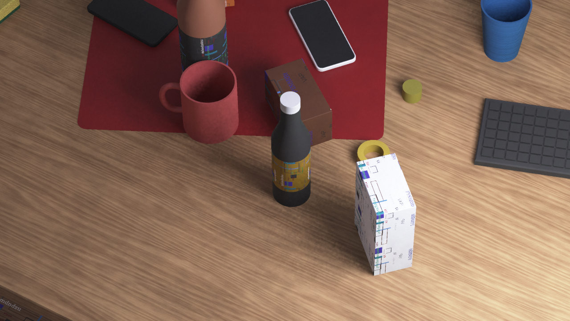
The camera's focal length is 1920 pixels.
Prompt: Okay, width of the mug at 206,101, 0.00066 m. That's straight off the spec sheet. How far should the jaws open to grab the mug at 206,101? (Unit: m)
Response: It looks closer to 0.11 m, so I'd double-check that 0.00066 m.

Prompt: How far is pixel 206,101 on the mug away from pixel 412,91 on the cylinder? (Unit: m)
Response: Close to 0.33 m.

